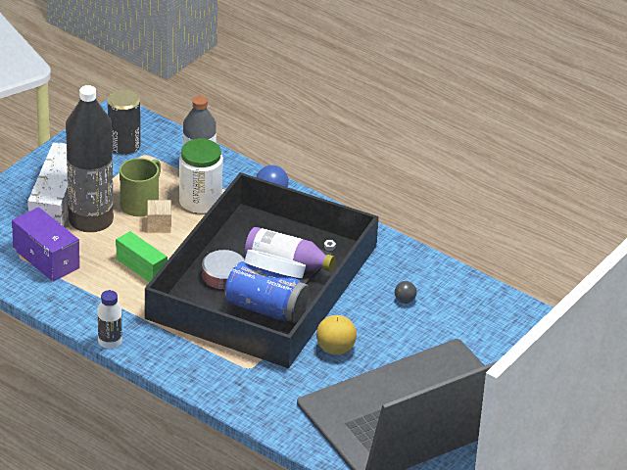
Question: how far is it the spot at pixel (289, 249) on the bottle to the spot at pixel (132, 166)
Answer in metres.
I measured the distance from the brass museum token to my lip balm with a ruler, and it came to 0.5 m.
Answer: 0.39

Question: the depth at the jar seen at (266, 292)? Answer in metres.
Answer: 4.5

